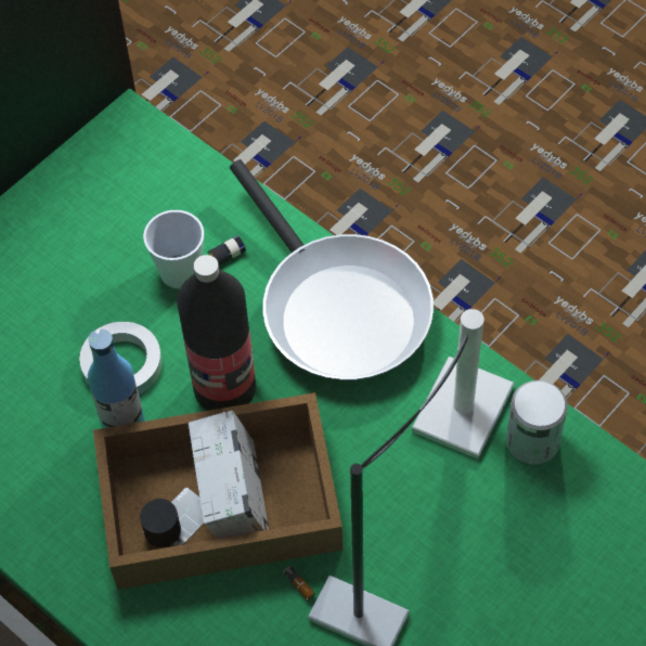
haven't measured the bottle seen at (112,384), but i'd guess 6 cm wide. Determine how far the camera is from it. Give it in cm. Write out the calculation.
True size ≈ 5.9 cm
Endpoints: (88, 383), (132, 372)
Apparent size = √((132 - 88)² + (383 - 372)²) = 45 px
Focal length ≈ 1650 px
Depth = focal length · true size / apparent size = 1650 · 5.9 / 45 = 216.3 cm
